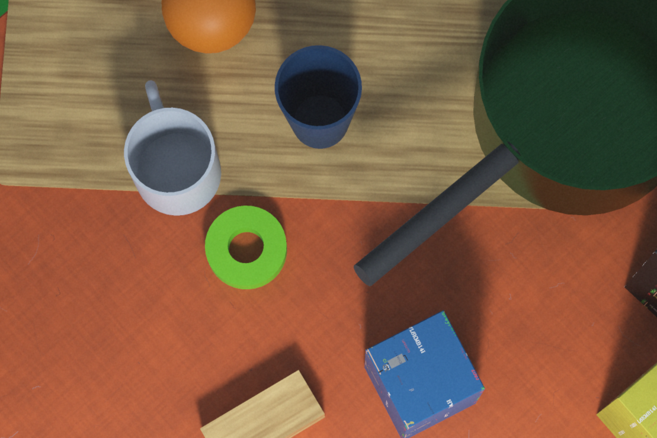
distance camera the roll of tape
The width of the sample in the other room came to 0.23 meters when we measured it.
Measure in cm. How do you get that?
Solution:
Actual span ≈ 7.1 cm
Endpoints: (208, 260), (284, 234)
Apparent span = √((284 - 208)² + (260 - 234)²) = 80 px
Focal length ≈ 1840 px
Depth = focal length × actual span / apparent span = 1840 × 7.1 / 80 = 163.3 cm
